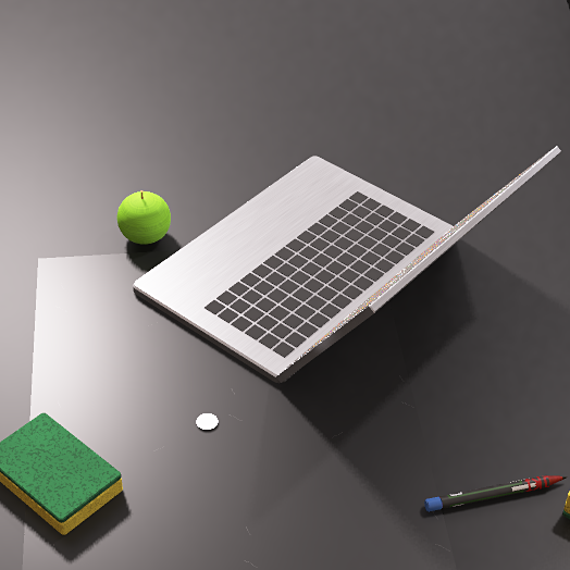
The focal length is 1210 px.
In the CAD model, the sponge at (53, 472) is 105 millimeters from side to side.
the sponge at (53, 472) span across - 105 millimeters
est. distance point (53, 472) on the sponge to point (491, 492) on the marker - 557 millimeters
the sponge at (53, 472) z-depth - 1529 millimeters
